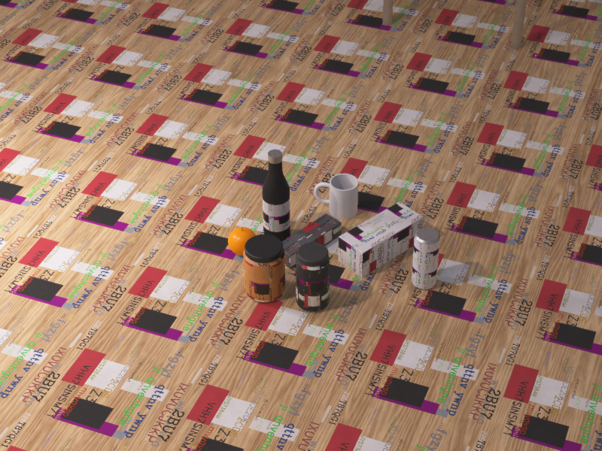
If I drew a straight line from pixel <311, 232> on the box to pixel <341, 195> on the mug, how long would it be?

Approx. 12 cm.

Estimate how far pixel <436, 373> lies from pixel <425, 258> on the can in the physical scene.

Approx. 26 cm.

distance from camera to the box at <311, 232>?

Approx. 255 cm.

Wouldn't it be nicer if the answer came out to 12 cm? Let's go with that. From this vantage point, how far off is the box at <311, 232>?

Approx. 255 cm.

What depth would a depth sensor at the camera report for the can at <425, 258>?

Approx. 240 cm.

